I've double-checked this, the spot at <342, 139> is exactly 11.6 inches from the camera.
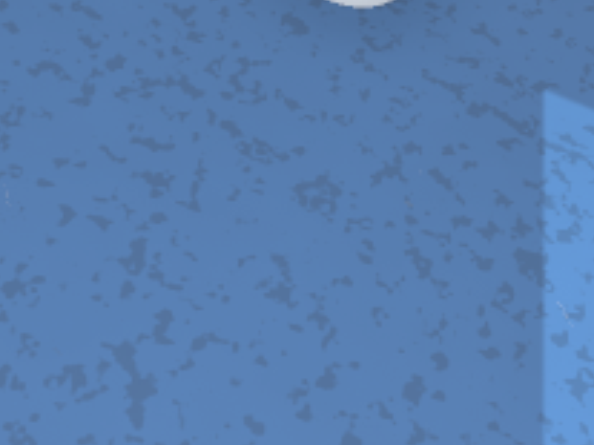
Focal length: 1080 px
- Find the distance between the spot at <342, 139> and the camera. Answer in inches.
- It's 11.6 inches, as stated.
